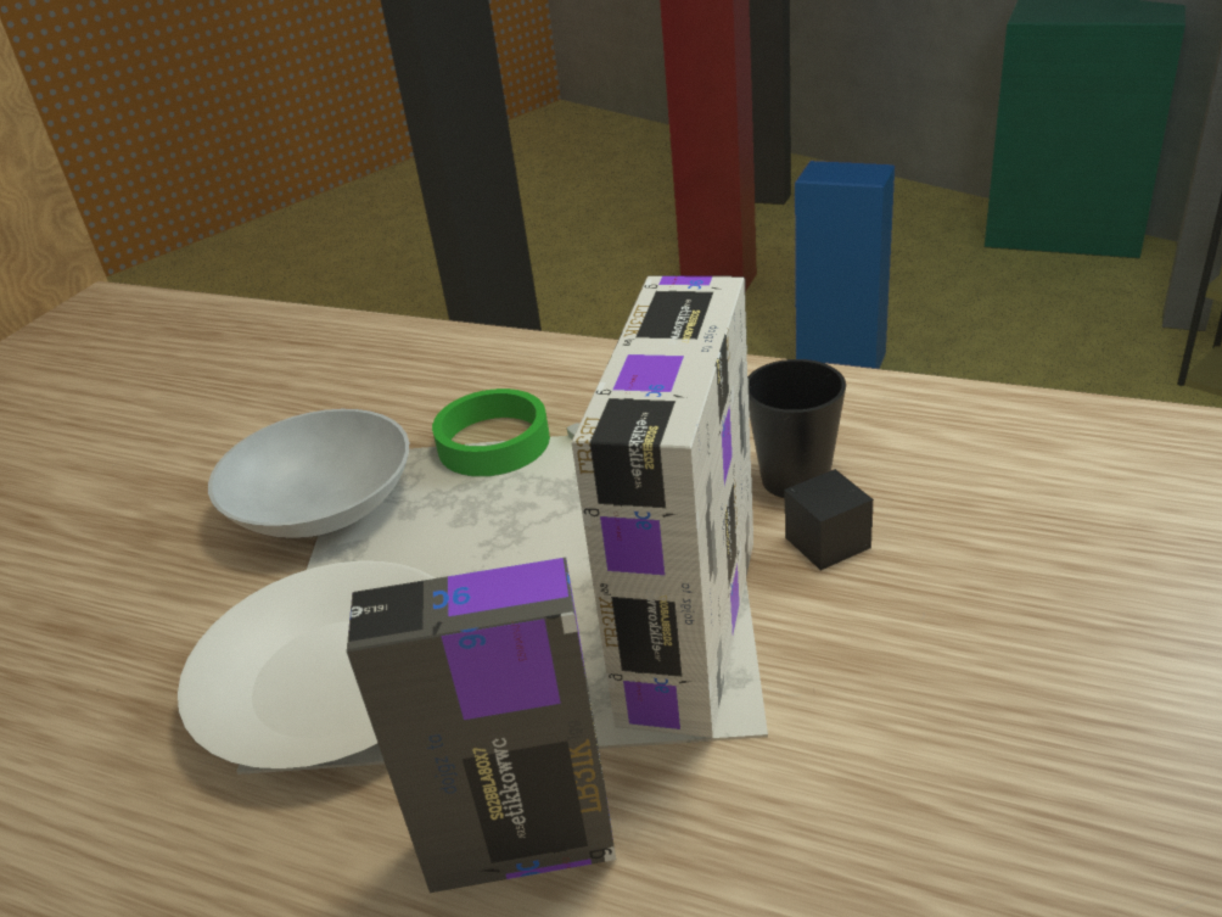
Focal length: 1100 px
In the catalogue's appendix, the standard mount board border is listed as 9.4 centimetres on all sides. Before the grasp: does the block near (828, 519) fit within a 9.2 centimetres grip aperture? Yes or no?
yes
